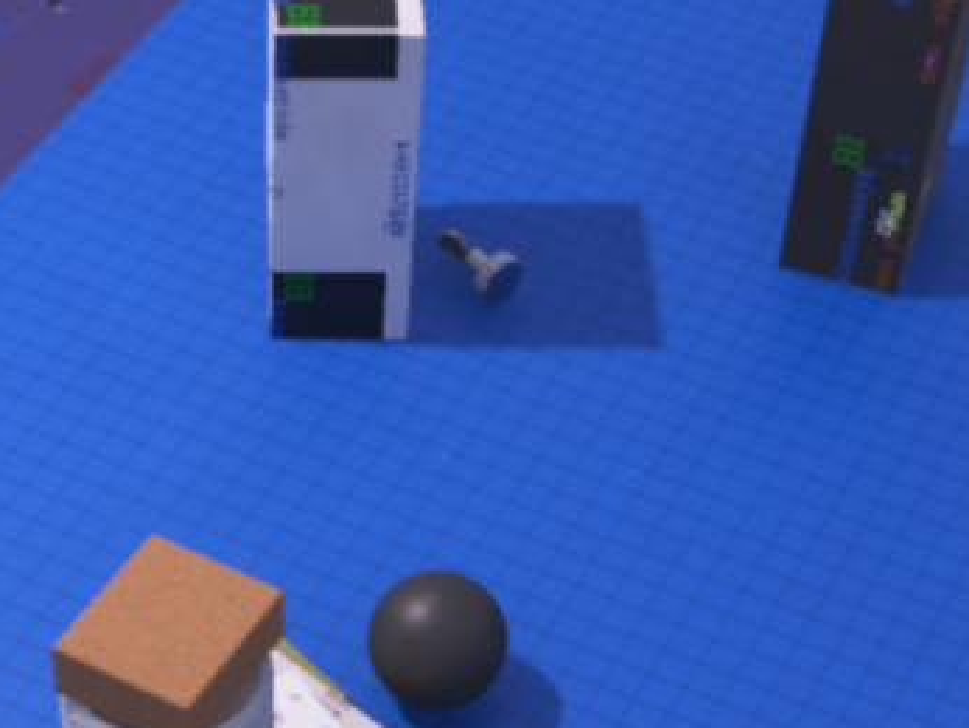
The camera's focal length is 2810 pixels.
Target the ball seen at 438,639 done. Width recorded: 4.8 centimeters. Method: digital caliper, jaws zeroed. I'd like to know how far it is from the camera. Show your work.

True size = 4.8 cm (your figure)
Endpoints: (387, 690), (486, 591)
Apparent size = sqrt((486 - 387)^2 + (690 - 591)^2) = 140 px
Distance from the camera = focal length * true size / apparent size = 2810 * 4.8 / 140 = 96.3 cm
